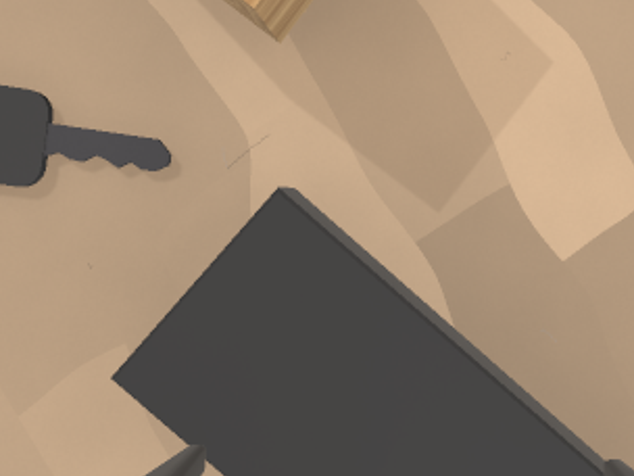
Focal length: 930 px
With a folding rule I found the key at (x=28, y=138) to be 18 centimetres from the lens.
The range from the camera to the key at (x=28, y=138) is 18 centimetres.
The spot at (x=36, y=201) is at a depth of 18.3 centimetres.
